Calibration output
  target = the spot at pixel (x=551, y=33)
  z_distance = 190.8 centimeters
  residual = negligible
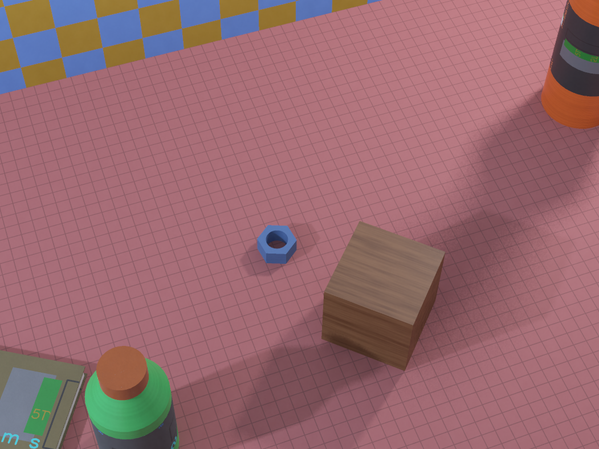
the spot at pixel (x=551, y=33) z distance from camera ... 190.8 centimeters
